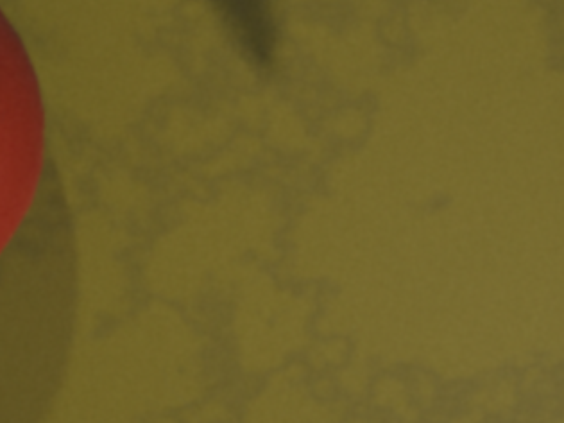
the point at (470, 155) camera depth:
0.16m
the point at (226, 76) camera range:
0.153m
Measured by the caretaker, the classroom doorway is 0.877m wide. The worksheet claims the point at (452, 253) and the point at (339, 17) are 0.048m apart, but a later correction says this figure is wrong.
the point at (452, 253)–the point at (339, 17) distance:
0.052m
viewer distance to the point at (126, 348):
0.173m
